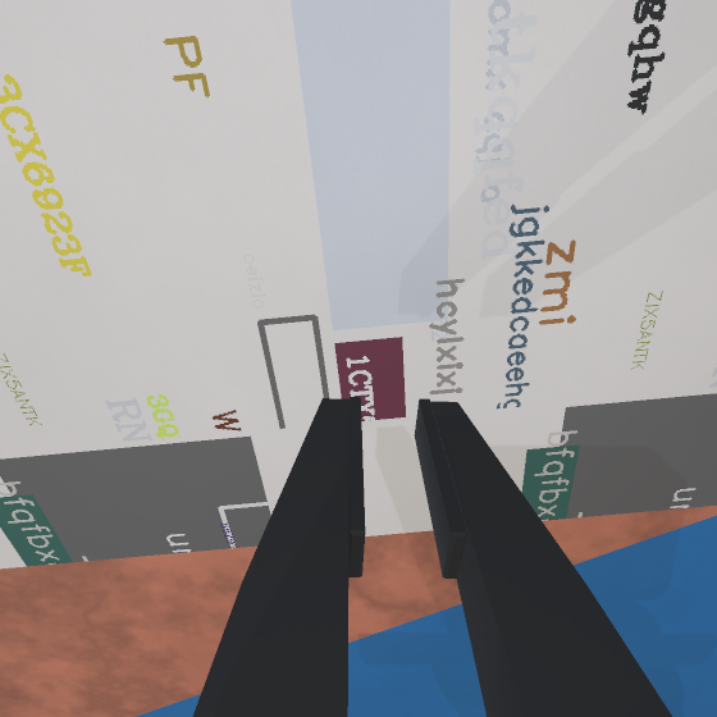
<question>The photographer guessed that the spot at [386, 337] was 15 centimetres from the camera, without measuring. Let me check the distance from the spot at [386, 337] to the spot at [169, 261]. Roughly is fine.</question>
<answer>6 centimetres</answer>
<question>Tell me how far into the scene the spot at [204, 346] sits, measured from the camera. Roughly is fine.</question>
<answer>12 centimetres</answer>
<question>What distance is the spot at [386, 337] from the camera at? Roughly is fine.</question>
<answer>12 centimetres</answer>
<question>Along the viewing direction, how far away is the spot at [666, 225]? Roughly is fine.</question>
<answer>10 centimetres</answer>
